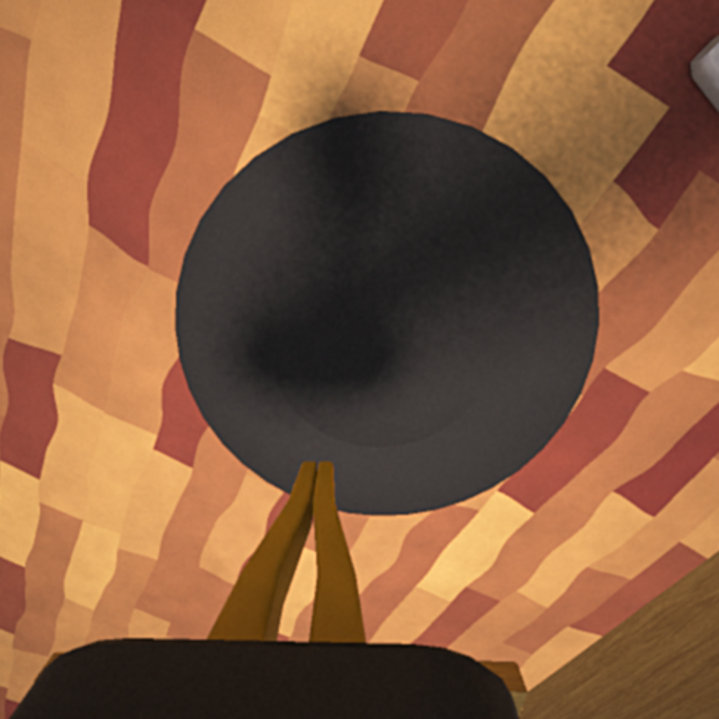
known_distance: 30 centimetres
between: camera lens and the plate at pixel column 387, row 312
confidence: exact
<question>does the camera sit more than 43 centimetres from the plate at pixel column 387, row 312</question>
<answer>No.</answer>
